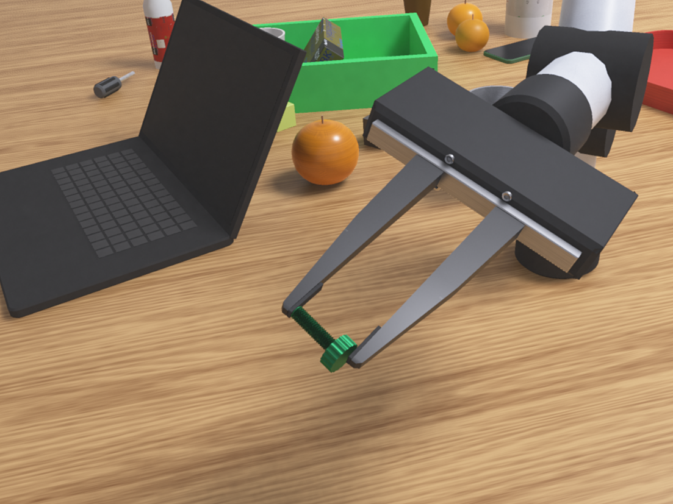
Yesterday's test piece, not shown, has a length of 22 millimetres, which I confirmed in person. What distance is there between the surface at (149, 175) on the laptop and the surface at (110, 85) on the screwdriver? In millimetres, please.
Around 384 millimetres.

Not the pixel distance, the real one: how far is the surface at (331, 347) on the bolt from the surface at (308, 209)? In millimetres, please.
Around 575 millimetres.

